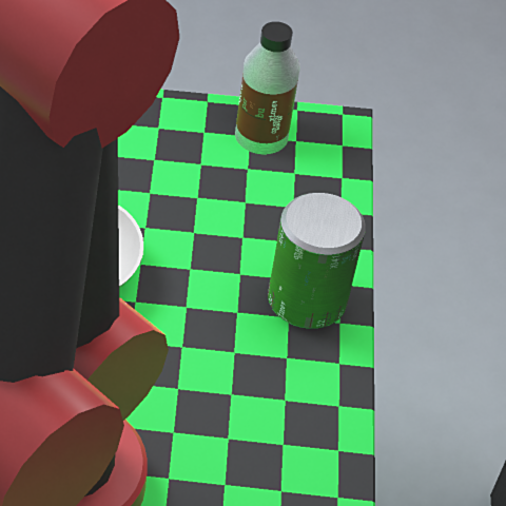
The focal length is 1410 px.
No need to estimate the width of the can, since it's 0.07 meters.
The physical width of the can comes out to 0.07 meters.
